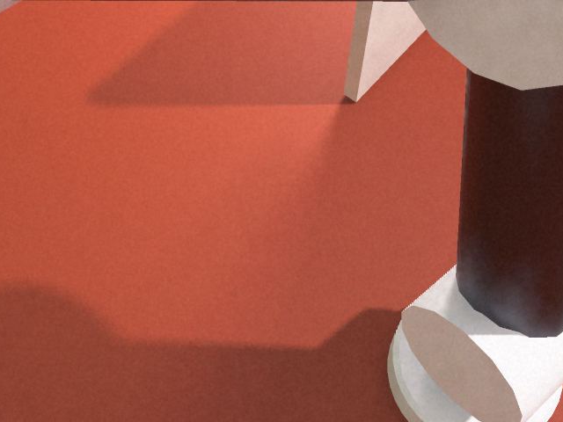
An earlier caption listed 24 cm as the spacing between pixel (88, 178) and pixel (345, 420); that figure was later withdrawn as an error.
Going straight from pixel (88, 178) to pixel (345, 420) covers 28.8 cm.
